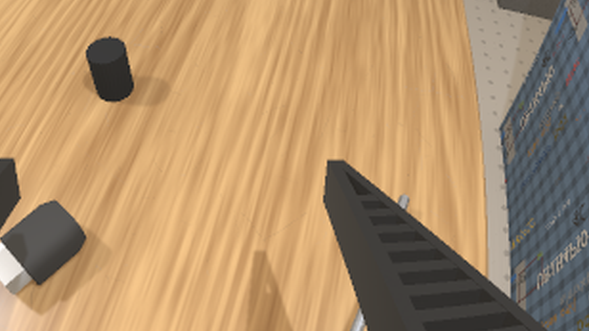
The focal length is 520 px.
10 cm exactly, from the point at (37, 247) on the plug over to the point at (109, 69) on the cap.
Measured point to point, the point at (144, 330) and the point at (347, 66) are 17.9 cm apart.
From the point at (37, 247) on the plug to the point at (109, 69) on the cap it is 10 cm.
